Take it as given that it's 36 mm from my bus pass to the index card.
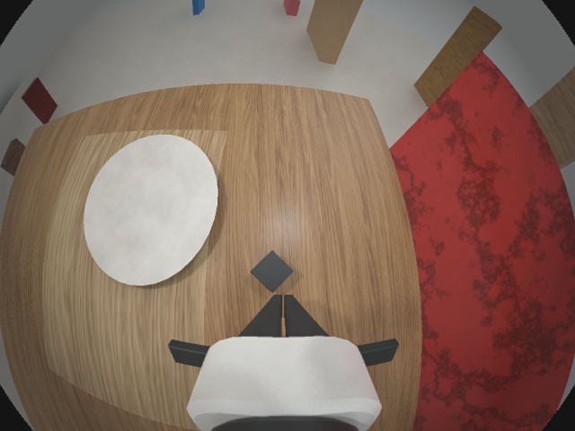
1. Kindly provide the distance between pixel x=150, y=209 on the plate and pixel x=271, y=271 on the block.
154 mm
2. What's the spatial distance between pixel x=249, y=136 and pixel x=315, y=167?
97 mm
